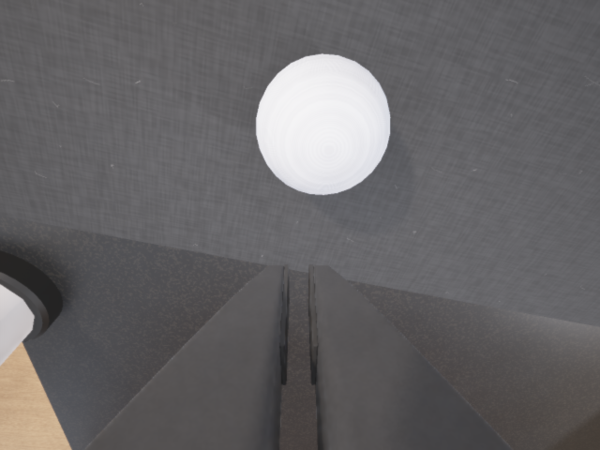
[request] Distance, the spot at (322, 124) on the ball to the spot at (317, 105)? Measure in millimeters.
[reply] 8
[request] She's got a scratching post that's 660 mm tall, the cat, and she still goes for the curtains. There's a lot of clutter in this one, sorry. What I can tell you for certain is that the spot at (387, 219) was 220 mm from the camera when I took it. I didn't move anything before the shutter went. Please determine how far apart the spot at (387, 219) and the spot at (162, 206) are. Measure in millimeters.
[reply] 162
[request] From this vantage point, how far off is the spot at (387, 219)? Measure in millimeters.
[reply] 220
